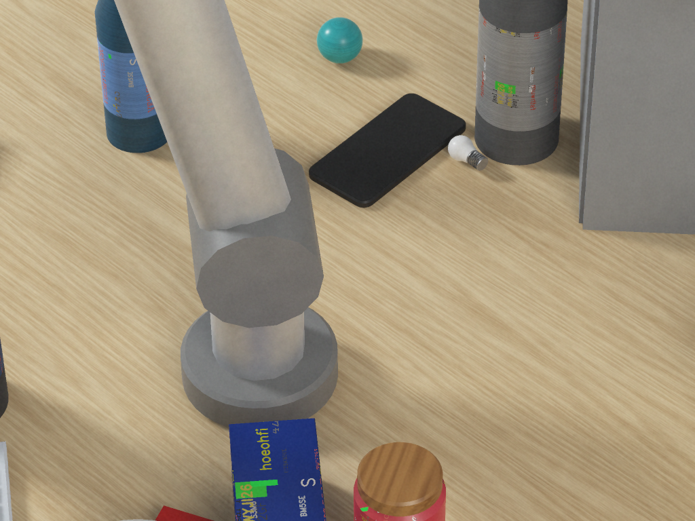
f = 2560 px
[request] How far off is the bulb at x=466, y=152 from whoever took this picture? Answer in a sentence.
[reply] The bulb at x=466, y=152 sits about 7.4 feet away.
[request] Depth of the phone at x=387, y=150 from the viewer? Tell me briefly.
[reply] Depth: 7.5 feet.
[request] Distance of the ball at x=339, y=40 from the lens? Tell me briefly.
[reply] 7.7 feet from the camera.
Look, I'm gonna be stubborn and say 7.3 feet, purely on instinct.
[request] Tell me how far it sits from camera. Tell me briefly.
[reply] Depth: 7.7 feet.
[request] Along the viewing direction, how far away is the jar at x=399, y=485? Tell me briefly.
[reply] About 6 feet from the camera.
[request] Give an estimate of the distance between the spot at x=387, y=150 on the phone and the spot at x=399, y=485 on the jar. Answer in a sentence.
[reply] My estimate is 1.7 feet.
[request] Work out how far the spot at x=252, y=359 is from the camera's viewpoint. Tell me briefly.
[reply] 6.6 feet or so.
